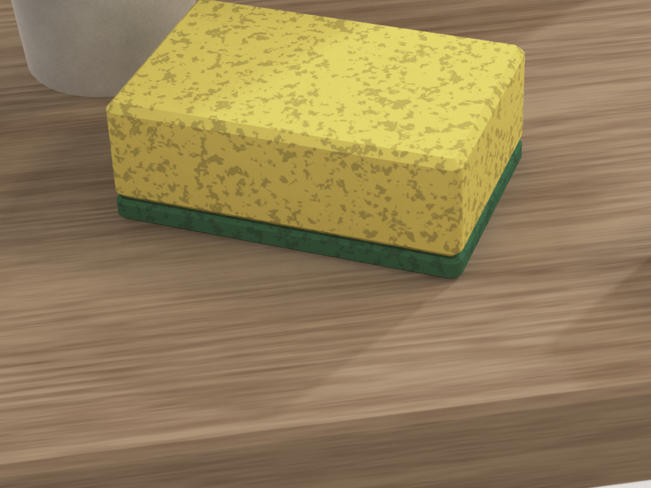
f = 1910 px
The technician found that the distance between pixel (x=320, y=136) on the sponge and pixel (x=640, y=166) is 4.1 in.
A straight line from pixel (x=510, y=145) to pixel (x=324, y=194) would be 2.4 in long.
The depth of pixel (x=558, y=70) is 23.2 in.
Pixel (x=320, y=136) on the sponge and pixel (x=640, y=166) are 4.1 in apart.
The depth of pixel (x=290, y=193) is 19.9 in.
